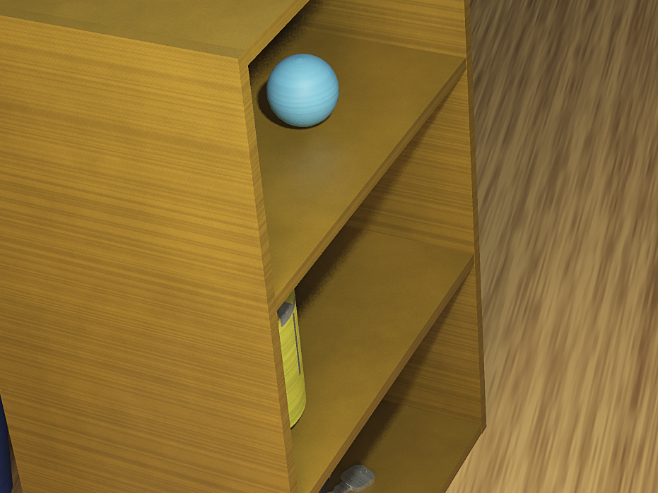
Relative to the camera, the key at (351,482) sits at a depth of 49.1 inches.
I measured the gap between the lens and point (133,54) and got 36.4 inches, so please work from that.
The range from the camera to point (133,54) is 36.4 inches.
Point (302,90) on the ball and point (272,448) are 7.9 inches apart.
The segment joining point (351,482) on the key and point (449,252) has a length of 6.6 inches.
